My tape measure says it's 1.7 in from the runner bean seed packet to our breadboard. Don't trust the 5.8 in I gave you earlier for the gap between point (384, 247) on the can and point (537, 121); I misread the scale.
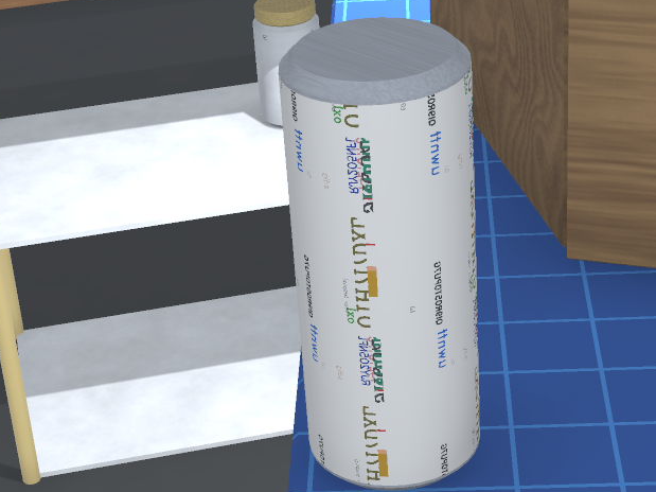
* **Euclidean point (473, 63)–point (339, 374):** 10.3 in.
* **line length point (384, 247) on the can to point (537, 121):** 7.6 in.
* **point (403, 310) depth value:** 19 in.
